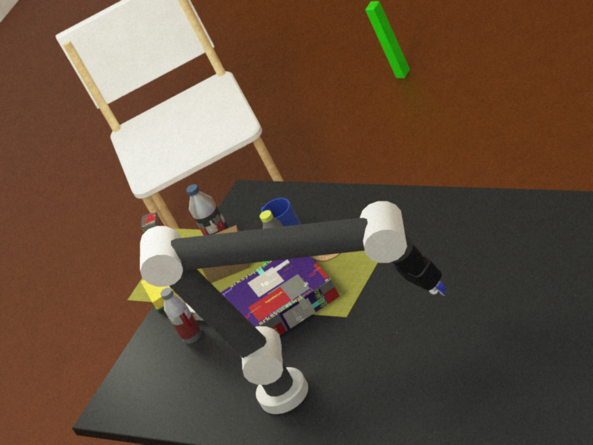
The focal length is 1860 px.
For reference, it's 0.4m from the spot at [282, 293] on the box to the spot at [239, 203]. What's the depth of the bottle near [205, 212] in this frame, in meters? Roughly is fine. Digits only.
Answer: 3.7
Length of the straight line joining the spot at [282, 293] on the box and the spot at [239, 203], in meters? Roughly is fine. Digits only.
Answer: 0.4
